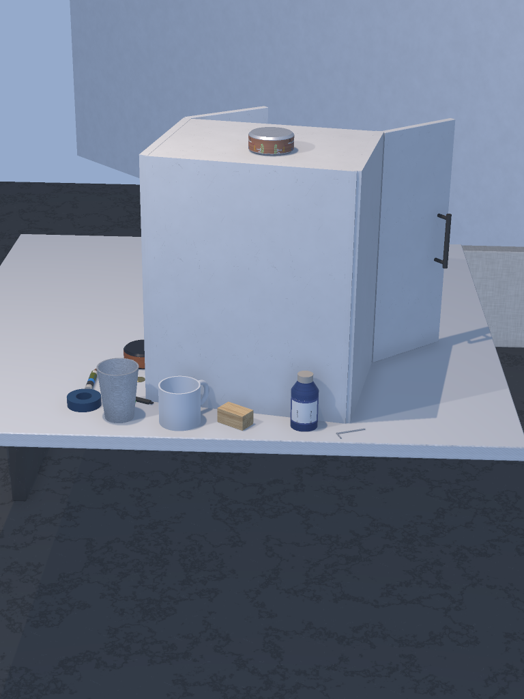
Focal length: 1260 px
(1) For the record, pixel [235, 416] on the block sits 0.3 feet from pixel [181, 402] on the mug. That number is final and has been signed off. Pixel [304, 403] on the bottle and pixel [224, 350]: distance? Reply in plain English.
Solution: In the real scene, pixel [304, 403] on the bottle and pixel [224, 350] are separated by 0.5 feet, point to point.
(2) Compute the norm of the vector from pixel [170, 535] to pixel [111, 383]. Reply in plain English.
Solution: The segment joining pixel [170, 535] and pixel [111, 383] has a length of 4 feet.
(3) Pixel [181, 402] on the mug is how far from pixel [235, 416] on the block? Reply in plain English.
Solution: Going straight from pixel [235, 416] on the block to pixel [181, 402] on the mug covers 0.3 feet.
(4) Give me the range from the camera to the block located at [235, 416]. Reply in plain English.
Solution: The depth of the block located at [235, 416] is 6.7 feet.
